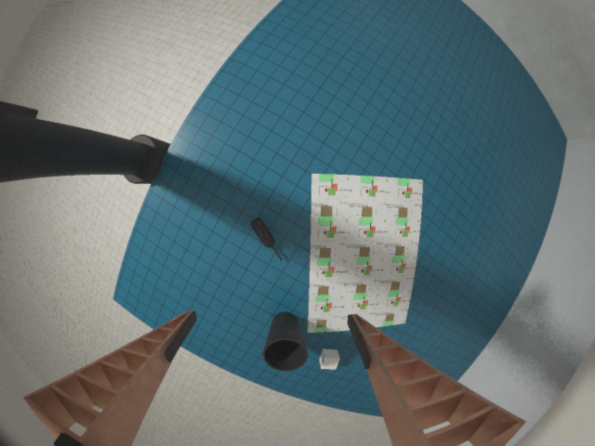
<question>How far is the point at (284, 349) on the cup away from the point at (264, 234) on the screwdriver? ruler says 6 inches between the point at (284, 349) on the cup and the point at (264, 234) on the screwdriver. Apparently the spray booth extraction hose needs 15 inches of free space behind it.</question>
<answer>6 inches, as you mentioned.</answer>
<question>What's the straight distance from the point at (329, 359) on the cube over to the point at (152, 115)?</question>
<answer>I get 44 inches.</answer>
